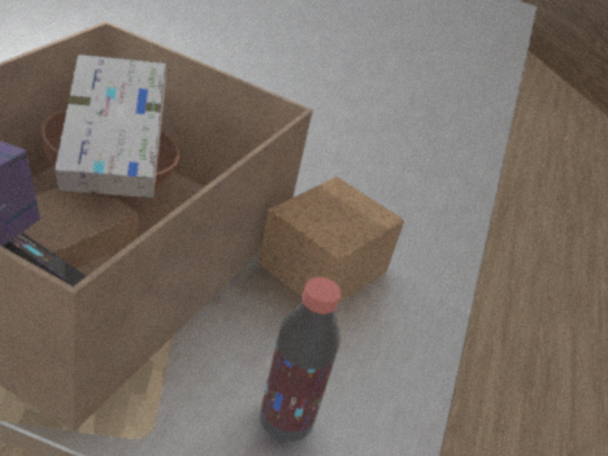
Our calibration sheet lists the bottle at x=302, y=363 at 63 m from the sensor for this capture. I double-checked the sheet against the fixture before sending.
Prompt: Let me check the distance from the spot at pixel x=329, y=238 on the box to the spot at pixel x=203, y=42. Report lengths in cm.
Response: 66.7 centimeters

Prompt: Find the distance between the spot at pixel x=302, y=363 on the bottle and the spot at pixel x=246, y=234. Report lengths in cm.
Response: 24.2 centimeters

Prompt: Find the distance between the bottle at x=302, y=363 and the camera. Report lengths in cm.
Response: Roughly 62.8 centimeters. The 63 m figure must have the wrong number or unit.

